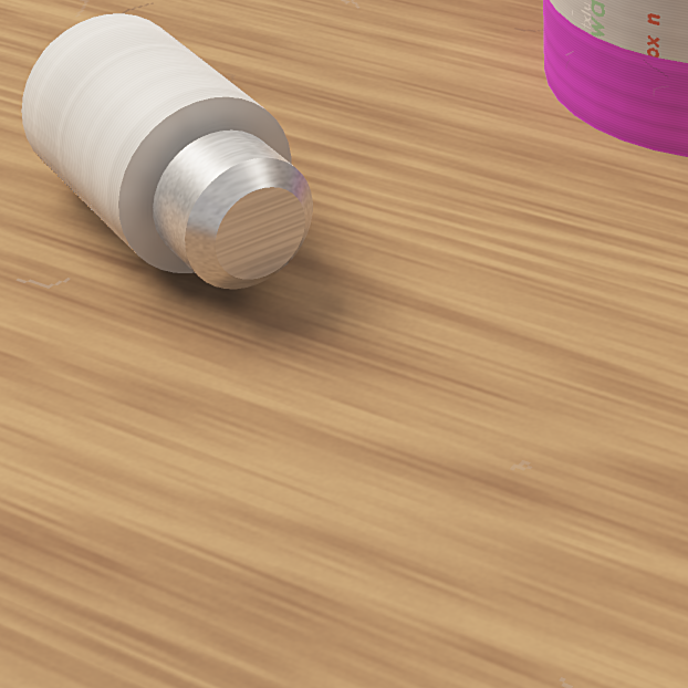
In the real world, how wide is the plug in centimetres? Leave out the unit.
2.4
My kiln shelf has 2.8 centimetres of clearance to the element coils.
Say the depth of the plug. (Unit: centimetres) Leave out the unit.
23.5
